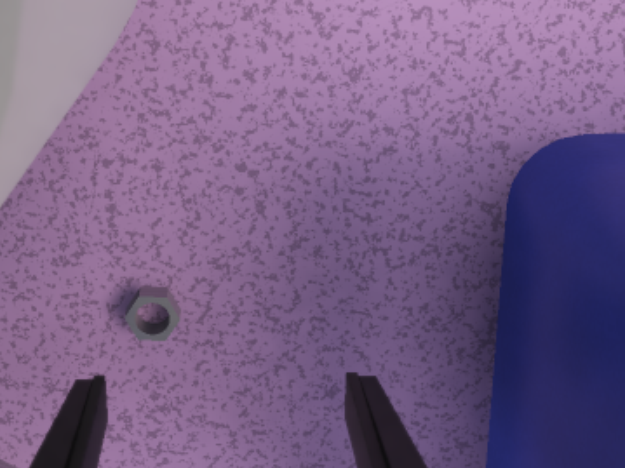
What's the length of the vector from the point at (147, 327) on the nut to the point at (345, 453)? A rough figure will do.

About 5 centimeters.

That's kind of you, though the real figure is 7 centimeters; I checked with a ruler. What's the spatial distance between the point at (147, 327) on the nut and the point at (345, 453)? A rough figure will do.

7 centimeters.

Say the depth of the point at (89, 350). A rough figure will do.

About 23 centimeters.

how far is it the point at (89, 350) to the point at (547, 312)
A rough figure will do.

About 12 centimeters.

